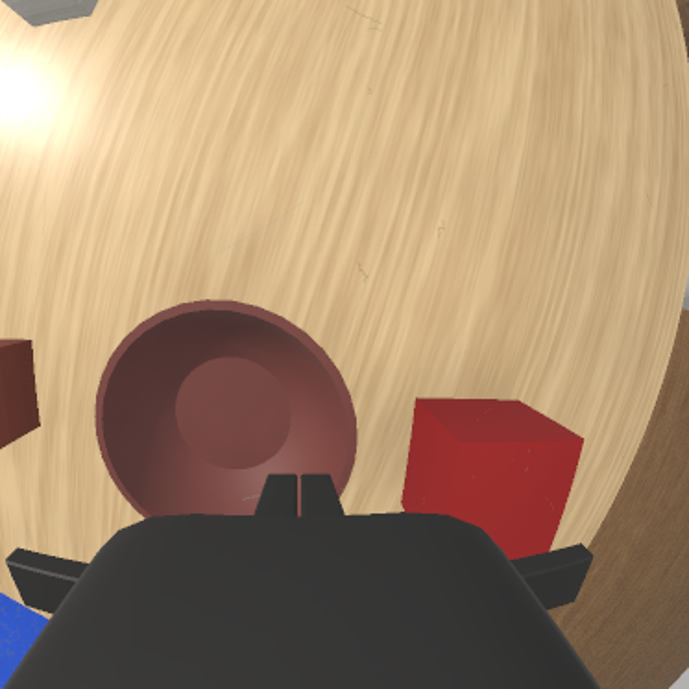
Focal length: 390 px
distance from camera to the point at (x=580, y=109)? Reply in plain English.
I'd estimate 14.1cm.

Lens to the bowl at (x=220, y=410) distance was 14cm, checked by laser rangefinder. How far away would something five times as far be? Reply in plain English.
That comes to 70cm.

